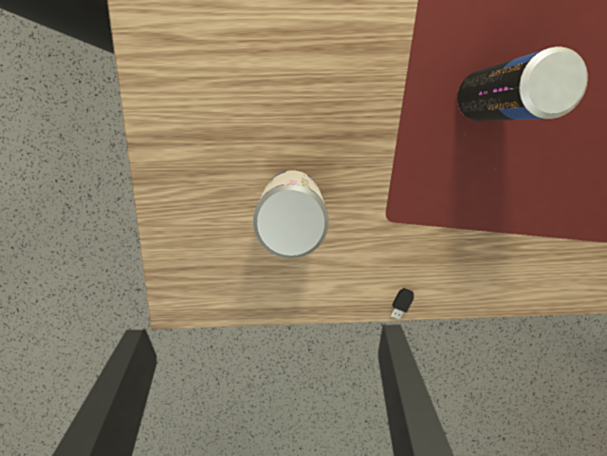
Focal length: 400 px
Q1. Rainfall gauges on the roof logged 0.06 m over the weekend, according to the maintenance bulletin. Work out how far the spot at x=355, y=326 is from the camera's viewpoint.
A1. 1.531 m

